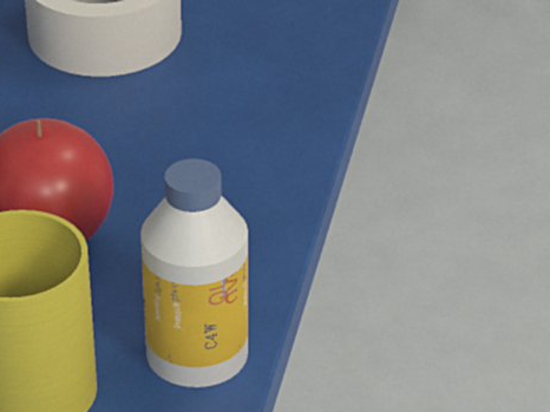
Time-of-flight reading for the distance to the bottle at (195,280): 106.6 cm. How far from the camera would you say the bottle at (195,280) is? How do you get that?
Depth = 106.6 cm, as given
Answer: 106.6 cm
